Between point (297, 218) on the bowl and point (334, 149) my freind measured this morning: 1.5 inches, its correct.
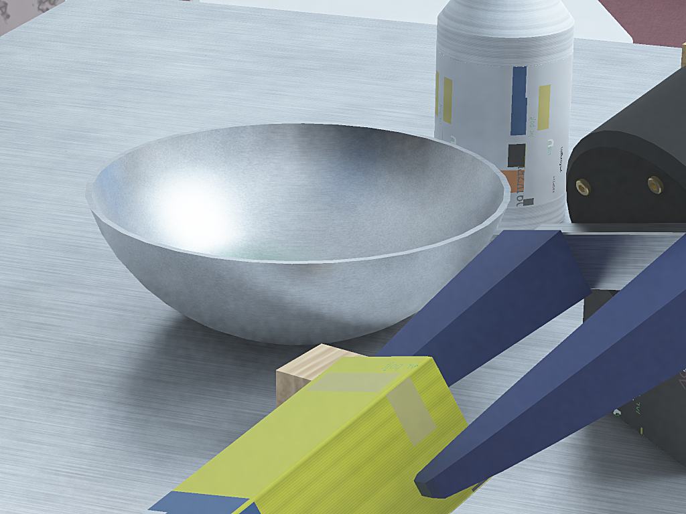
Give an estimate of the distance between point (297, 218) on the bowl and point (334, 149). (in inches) 1.5 inches
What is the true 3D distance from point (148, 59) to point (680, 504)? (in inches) 24.8 inches
